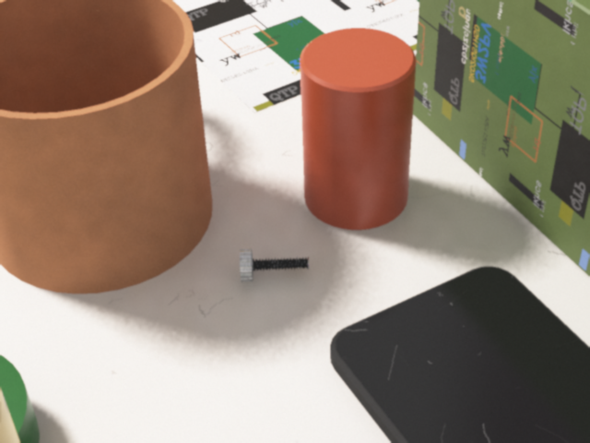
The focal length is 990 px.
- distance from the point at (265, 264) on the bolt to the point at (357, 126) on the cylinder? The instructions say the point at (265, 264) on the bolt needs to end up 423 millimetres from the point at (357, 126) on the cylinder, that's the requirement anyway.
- roughly 60 millimetres
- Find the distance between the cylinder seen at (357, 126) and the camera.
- roughly 351 millimetres
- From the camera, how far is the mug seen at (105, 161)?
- roughly 327 millimetres
